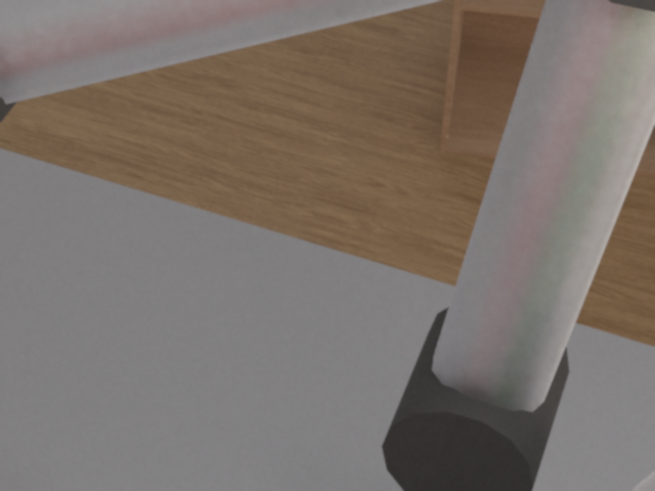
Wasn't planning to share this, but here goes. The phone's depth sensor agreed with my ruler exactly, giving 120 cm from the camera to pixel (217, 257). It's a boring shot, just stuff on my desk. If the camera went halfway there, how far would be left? 60 cm.
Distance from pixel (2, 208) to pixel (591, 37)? Around 65.7 cm.
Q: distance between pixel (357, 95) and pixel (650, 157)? Around 44.6 cm.
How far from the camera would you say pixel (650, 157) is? Around 240.7 cm.
